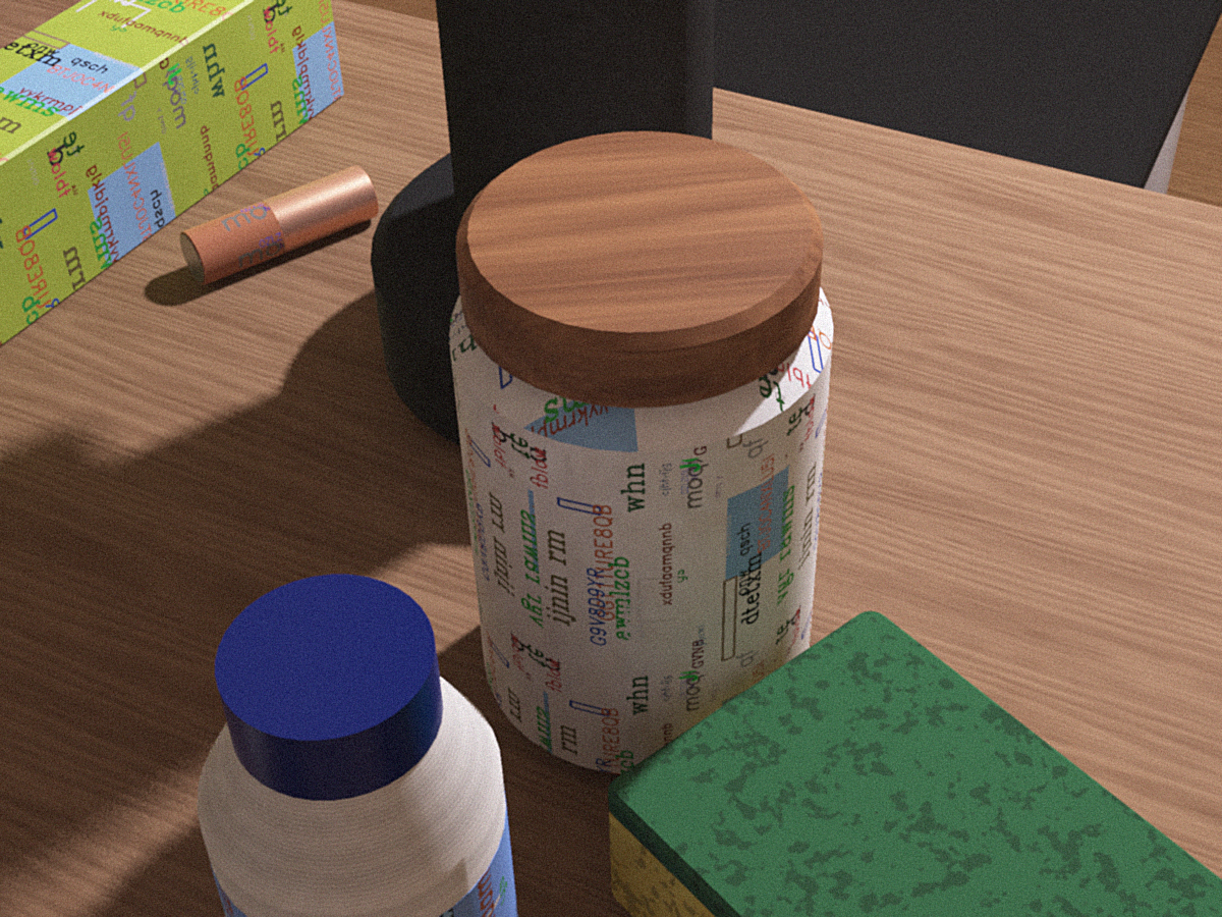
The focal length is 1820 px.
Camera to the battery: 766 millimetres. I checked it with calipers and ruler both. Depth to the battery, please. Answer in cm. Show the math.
Distance from the camera ≈ 76.6 cm (from the question)
So the depth is 76.6 cm.
